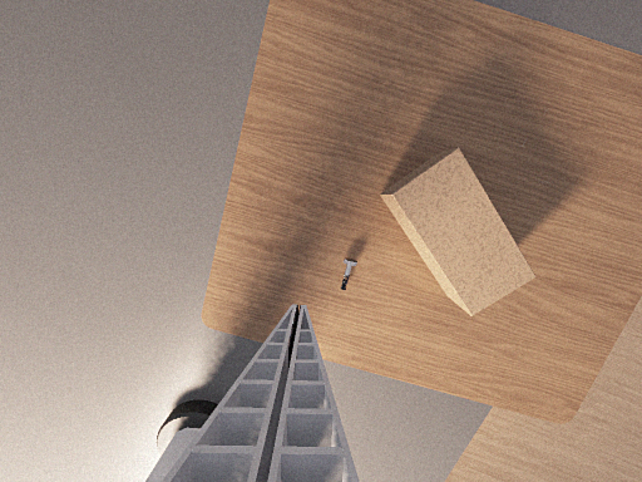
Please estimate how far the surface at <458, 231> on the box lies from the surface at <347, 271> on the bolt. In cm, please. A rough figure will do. 11
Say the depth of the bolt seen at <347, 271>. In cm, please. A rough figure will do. 26
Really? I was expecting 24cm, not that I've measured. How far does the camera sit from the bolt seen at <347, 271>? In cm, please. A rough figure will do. 26
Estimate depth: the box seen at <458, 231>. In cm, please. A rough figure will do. 21
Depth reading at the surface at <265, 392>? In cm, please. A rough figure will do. 7
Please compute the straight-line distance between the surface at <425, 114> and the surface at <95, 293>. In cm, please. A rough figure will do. 39
